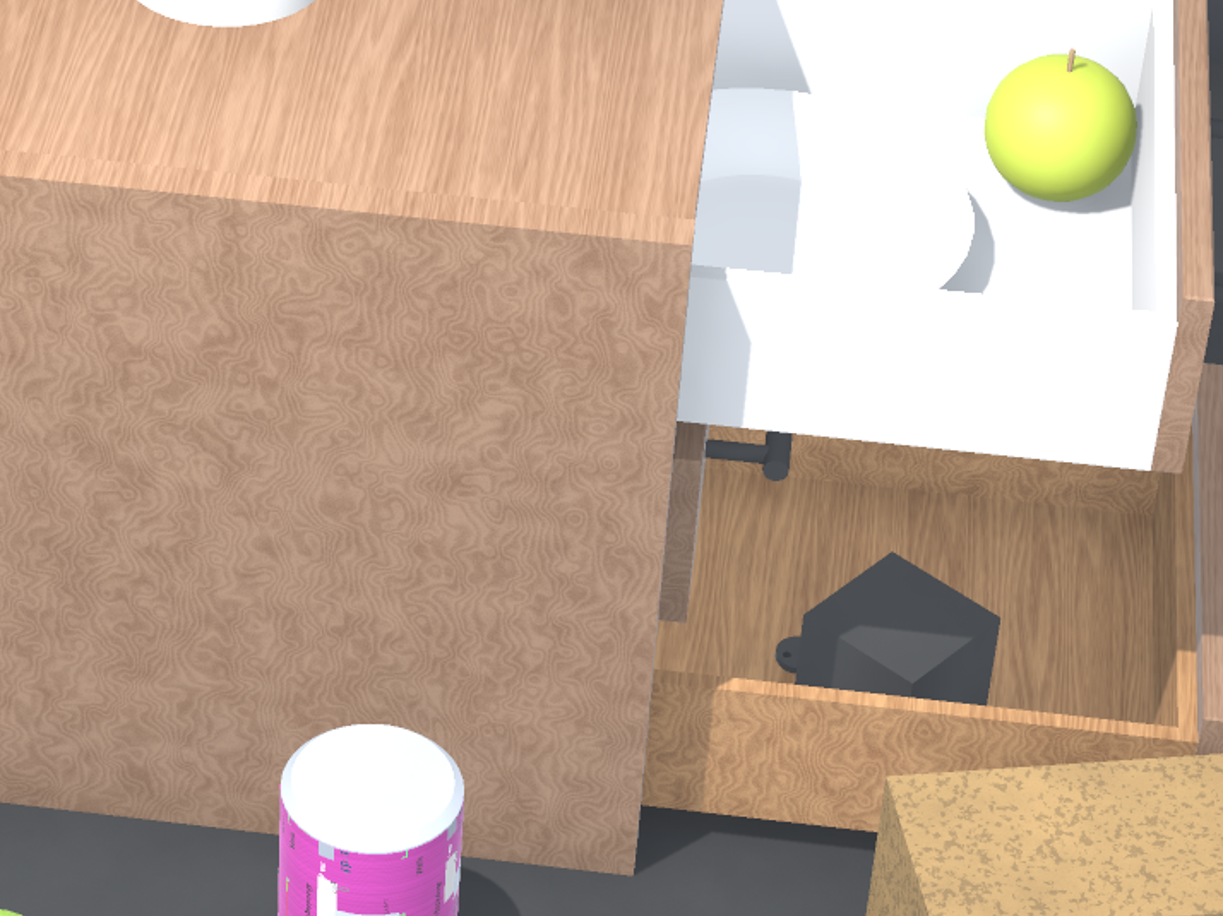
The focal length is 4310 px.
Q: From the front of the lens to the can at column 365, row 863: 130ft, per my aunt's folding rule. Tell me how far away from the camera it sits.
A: Roughly 5.6ft. The 130ft figure must have the wrong number or unit.
